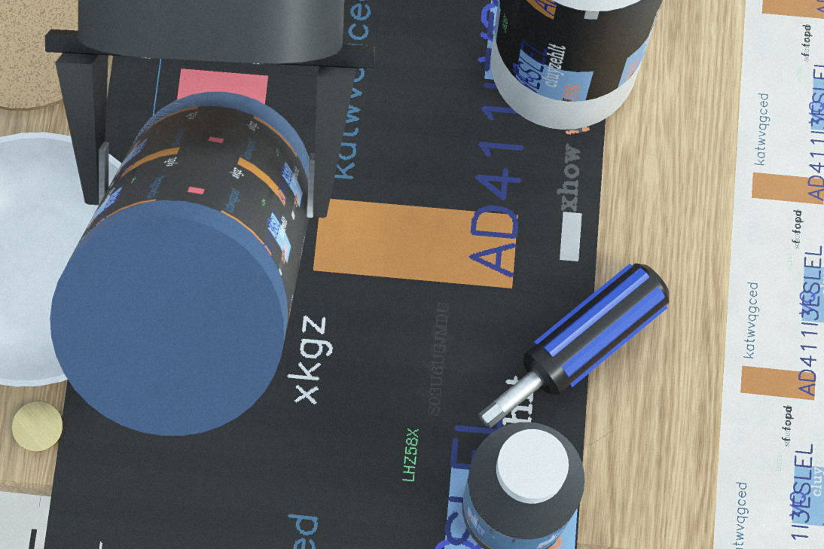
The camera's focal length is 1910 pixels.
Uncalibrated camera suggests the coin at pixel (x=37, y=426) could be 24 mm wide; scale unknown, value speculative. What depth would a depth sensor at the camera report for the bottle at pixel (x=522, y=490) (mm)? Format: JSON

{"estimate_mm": 810}

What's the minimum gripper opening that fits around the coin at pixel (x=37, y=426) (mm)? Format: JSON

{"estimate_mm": 25}

